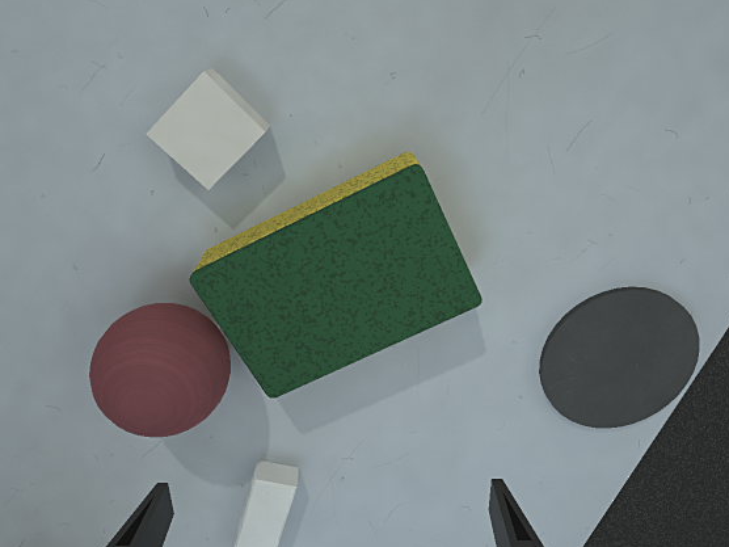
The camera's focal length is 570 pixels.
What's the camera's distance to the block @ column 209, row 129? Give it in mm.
230
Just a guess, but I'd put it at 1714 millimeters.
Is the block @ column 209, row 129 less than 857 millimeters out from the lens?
Yes
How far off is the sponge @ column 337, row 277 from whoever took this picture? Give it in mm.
242
